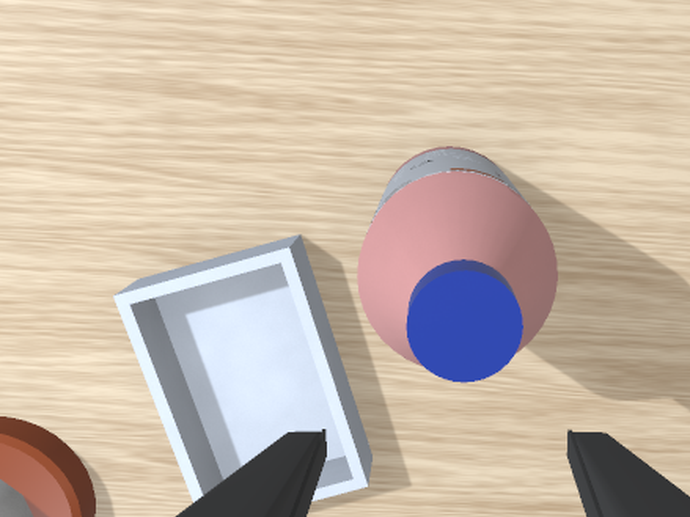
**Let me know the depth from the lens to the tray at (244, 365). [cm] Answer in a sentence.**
I'd say 40 cm.

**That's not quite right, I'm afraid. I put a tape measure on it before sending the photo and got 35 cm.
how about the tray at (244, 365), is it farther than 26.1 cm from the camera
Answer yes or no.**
Yes

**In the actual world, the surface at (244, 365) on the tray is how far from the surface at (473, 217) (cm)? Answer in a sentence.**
I get 17.2 cm.

